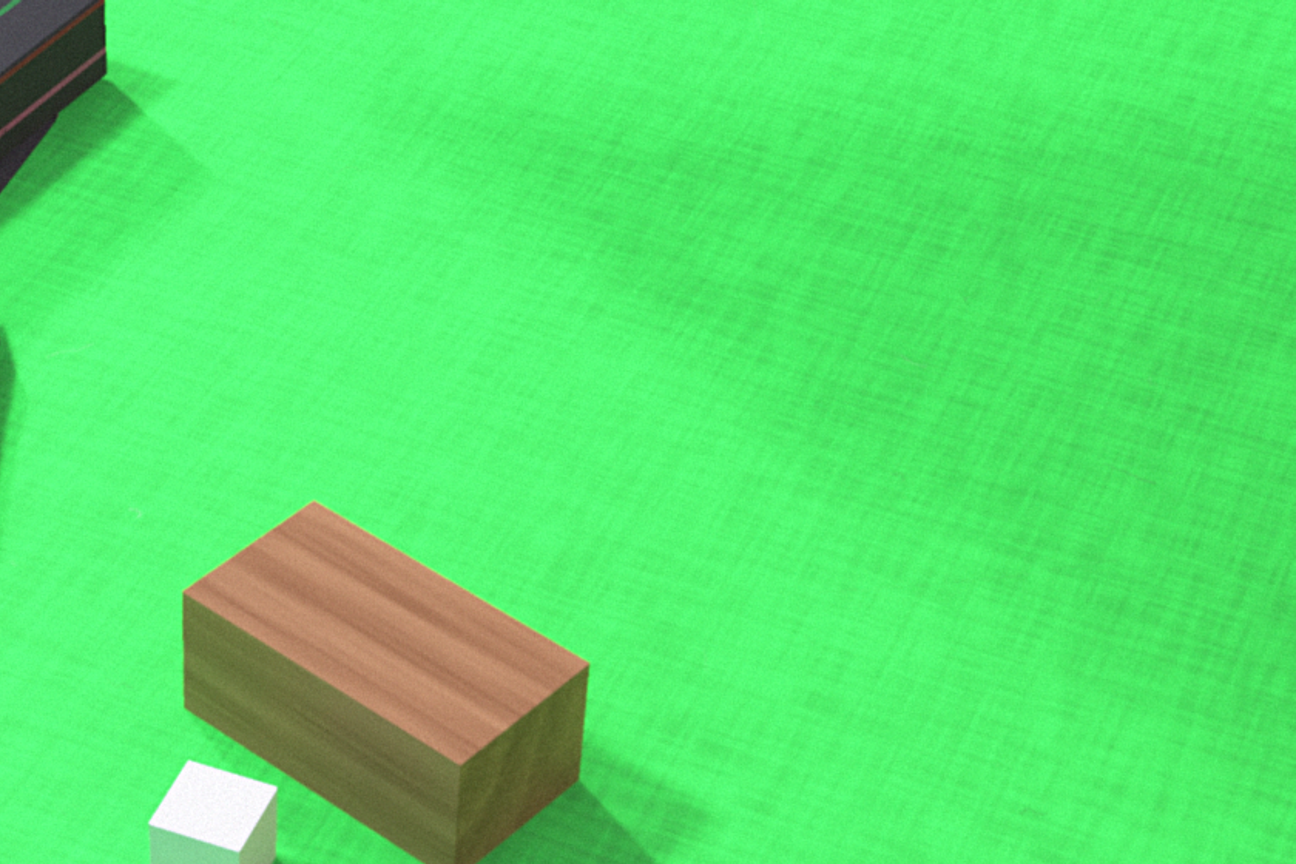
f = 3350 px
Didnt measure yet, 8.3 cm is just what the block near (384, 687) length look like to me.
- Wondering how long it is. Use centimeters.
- roughly 8.5 cm
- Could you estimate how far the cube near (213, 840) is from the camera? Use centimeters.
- roughly 65.4 cm
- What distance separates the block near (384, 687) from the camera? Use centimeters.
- roughly 66.8 cm
